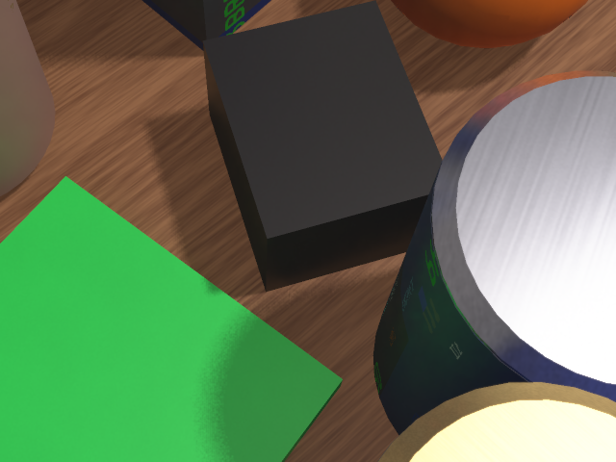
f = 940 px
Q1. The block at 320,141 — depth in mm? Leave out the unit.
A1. 262

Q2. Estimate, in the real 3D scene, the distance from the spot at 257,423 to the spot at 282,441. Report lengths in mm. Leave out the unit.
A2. 9

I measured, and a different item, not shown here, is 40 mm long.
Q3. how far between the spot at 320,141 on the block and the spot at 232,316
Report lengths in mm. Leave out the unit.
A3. 58

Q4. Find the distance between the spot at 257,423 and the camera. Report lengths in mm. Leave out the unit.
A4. 264

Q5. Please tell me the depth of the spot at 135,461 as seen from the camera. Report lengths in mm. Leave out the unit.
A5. 259

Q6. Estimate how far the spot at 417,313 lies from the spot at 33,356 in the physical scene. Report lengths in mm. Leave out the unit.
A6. 122

